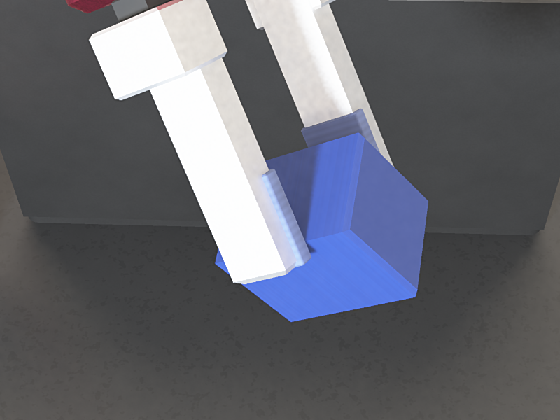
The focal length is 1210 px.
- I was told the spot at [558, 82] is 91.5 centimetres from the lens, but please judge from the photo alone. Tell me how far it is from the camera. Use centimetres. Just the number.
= 68
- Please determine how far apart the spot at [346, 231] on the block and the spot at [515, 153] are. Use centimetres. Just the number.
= 42.1
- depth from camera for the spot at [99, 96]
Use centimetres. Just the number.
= 70.7
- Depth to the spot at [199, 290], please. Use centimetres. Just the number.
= 77.9
